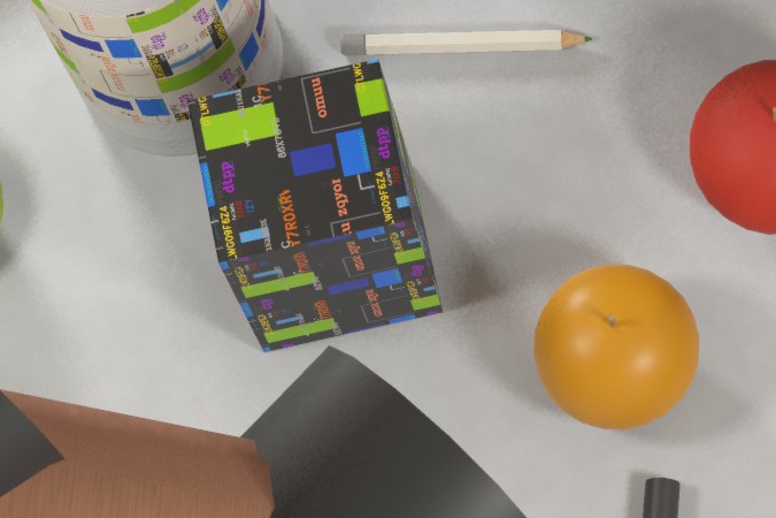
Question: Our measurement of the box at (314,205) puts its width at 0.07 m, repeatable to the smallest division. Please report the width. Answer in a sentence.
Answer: The physical width of the box at (314,205) comes out to 0.07 m.

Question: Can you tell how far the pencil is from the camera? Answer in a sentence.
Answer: Seen from the camera, the pencil lies at a depth of 1.3 m.

